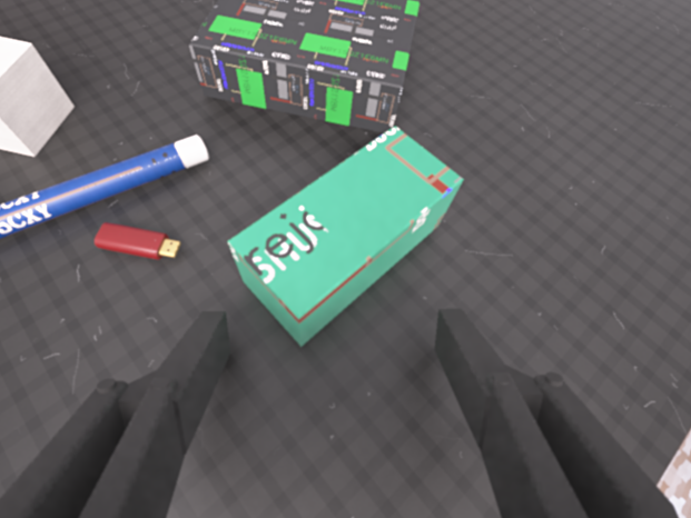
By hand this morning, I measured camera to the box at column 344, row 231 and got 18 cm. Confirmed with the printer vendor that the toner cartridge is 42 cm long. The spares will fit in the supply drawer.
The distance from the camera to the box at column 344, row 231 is 18 cm.
